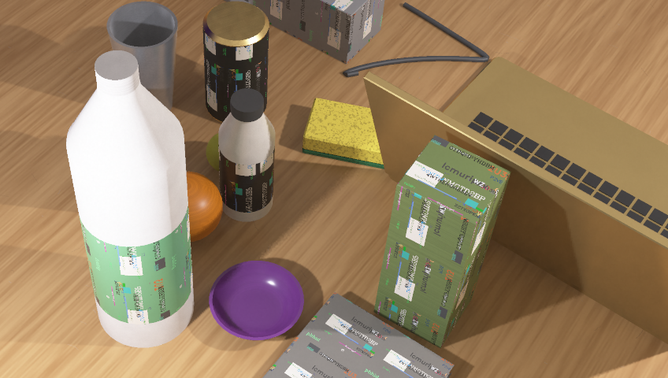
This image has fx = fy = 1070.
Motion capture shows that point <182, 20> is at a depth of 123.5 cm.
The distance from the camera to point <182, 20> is 123.5 cm.
